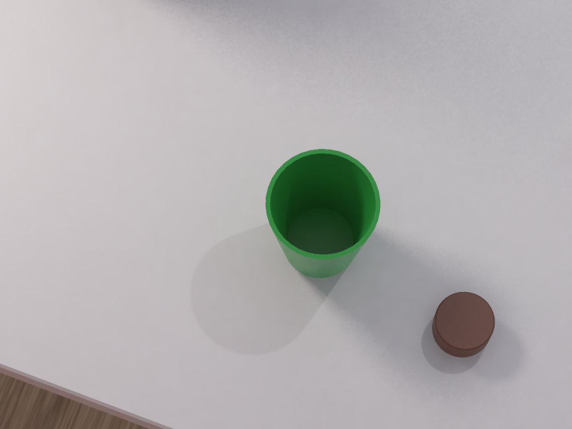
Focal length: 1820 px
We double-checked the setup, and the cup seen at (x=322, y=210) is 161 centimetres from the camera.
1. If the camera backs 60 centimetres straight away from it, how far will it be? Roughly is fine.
221 centimetres.
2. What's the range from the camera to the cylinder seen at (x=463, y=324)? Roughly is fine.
155 centimetres.
